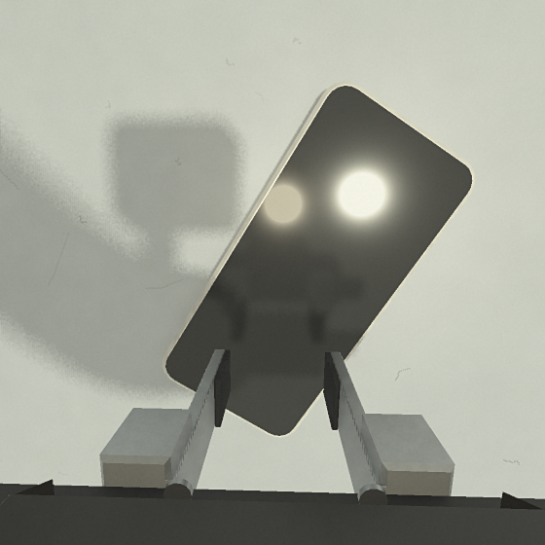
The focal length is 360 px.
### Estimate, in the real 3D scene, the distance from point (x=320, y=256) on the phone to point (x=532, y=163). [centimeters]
~9 centimetres

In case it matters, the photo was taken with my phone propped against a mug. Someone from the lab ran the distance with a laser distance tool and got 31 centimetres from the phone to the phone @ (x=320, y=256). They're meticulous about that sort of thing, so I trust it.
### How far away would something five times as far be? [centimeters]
155 centimetres

